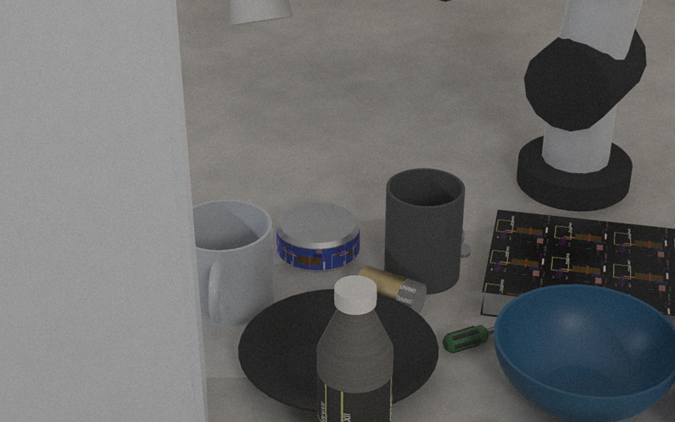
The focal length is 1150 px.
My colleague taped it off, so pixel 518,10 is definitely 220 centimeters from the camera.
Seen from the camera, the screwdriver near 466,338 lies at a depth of 131 centimeters.
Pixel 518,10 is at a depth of 220 centimeters.
